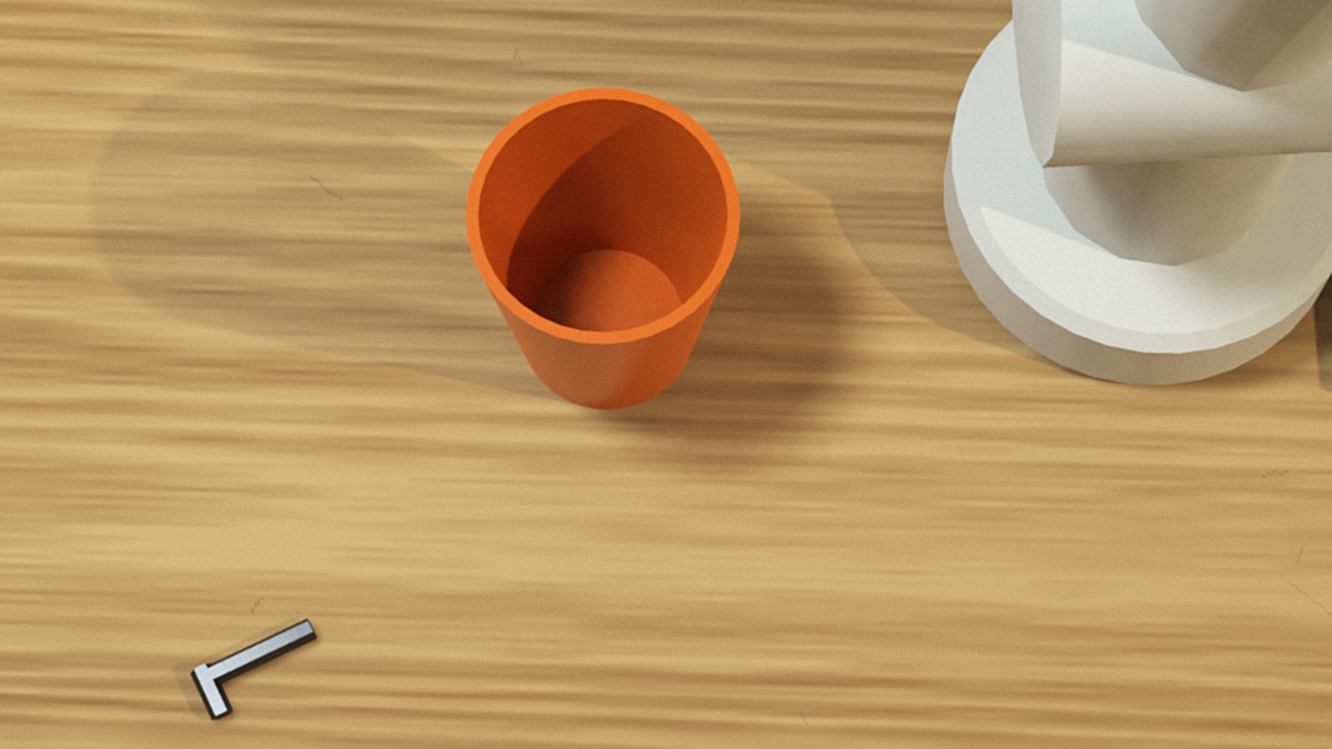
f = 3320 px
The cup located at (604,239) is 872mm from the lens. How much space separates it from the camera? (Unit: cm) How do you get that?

Distance = 87.2 cm (as stated)
No estimate is needed, so the answer is 87.2 cm.
